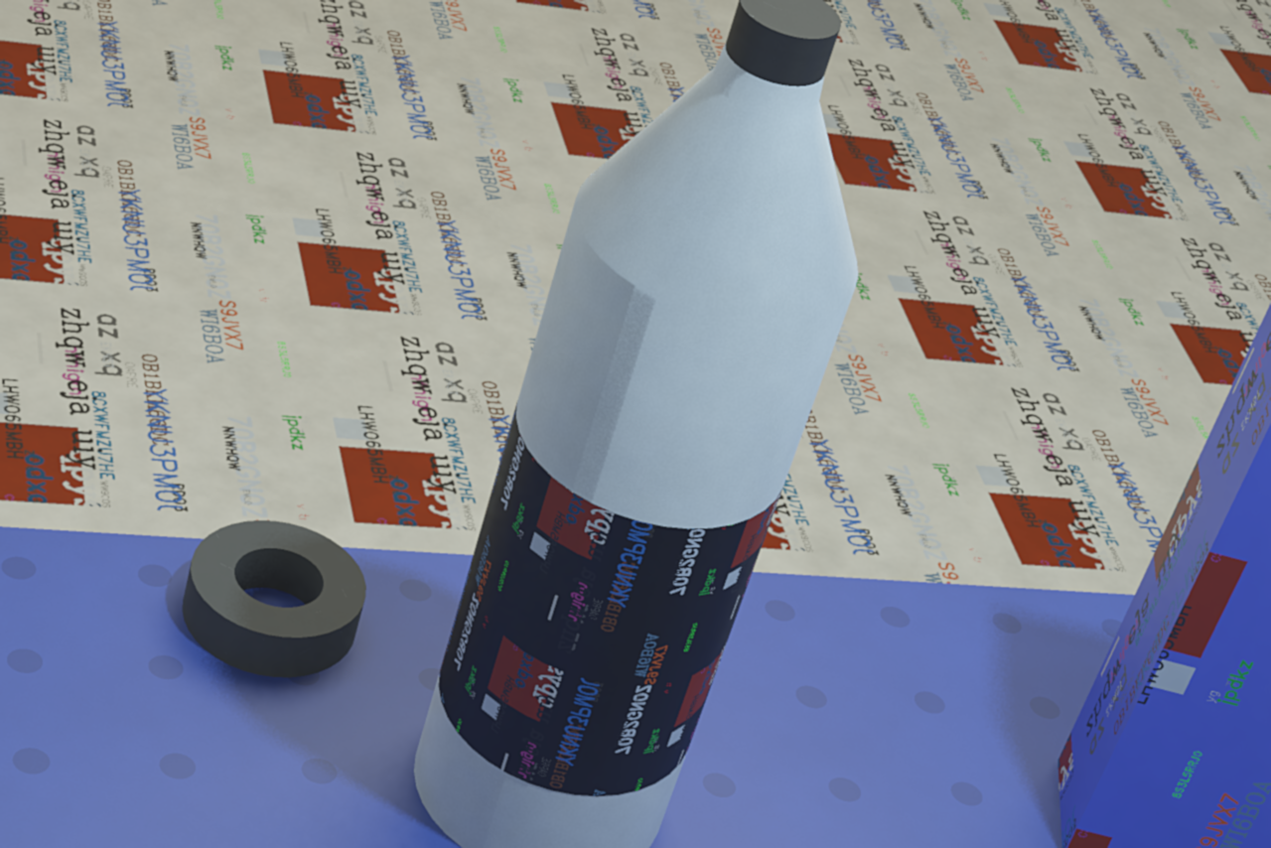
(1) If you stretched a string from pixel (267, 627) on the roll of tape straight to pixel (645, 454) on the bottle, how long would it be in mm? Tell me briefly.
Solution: Just about 201 mm.
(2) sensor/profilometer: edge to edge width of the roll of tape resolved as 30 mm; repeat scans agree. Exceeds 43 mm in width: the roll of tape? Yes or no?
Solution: No
